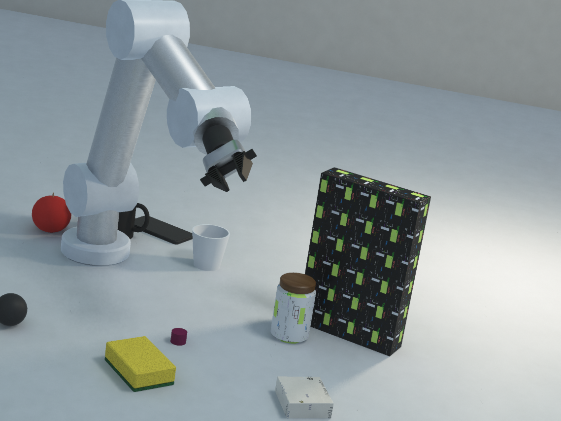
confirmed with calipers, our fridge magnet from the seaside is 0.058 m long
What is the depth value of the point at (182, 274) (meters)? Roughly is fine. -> 2.2 m
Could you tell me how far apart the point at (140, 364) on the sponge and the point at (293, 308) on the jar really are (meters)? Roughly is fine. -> 0.3 m
